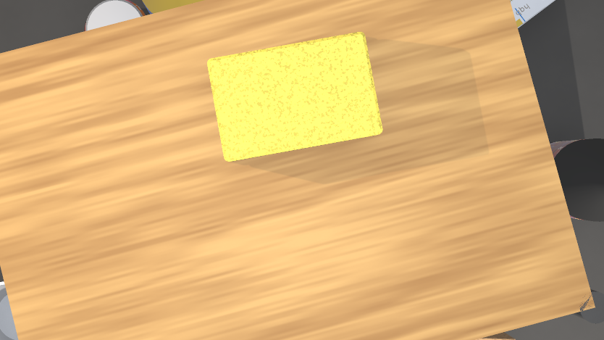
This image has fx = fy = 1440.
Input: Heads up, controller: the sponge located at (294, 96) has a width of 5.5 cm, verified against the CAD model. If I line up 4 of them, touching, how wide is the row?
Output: It works out to 22 cm.
